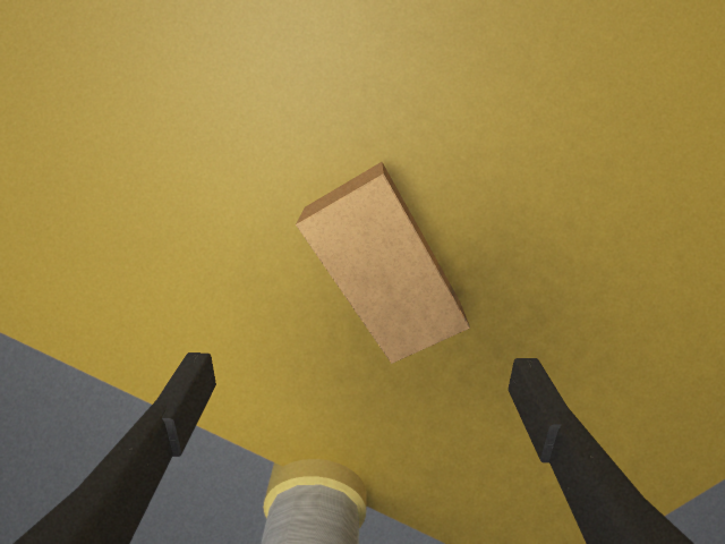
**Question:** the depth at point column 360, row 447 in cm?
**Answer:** approximately 34.5 cm

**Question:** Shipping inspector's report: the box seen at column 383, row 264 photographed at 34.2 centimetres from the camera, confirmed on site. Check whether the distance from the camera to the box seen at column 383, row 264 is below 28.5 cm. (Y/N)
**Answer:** N

